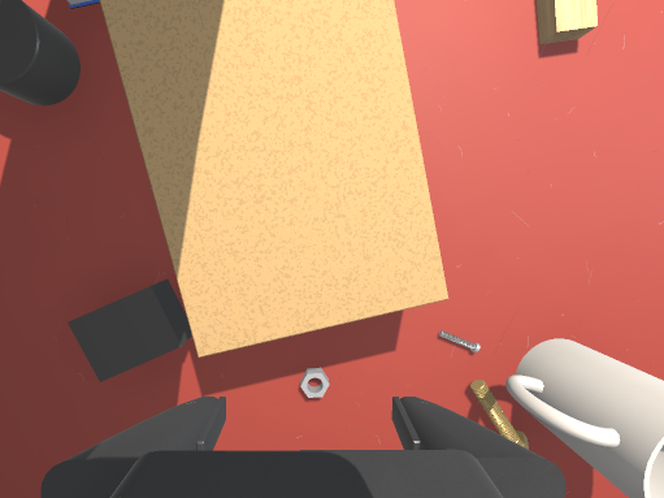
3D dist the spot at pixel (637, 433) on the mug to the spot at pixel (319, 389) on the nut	19 centimeters
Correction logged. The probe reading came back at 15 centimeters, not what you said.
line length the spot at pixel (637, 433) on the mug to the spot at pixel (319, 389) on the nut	15 centimeters
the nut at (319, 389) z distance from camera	21 centimeters
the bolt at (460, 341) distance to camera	21 centimeters
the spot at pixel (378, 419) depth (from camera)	22 centimeters
